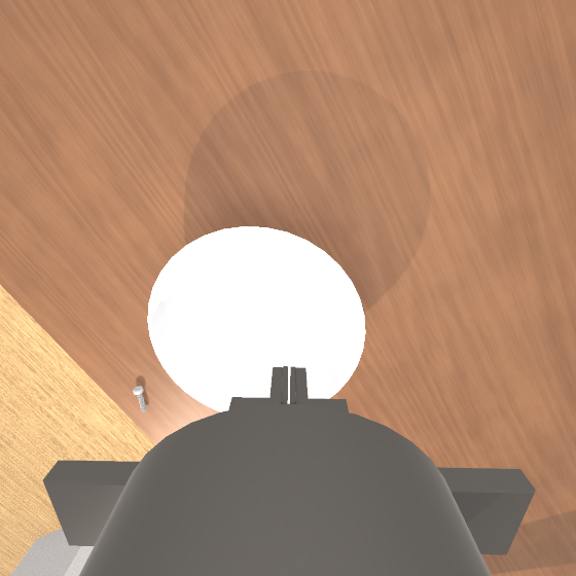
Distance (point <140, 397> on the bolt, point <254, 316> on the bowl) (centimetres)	15.2
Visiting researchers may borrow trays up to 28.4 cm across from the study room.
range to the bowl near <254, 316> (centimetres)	27.8
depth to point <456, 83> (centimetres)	21.1
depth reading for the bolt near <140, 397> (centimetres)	31.6
